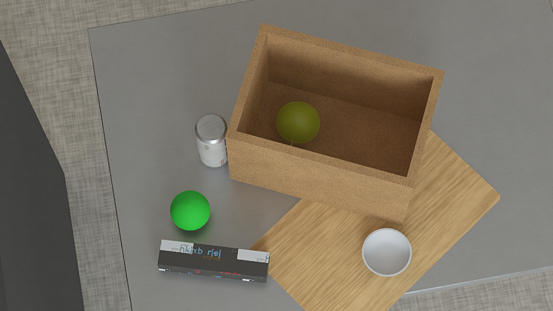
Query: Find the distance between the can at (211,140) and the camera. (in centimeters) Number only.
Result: 236
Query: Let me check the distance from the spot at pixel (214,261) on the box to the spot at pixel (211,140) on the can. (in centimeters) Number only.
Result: 20
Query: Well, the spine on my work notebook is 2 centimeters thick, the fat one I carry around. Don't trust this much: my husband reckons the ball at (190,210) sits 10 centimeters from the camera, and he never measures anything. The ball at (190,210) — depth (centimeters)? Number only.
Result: 239
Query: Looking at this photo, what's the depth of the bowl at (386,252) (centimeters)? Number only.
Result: 243
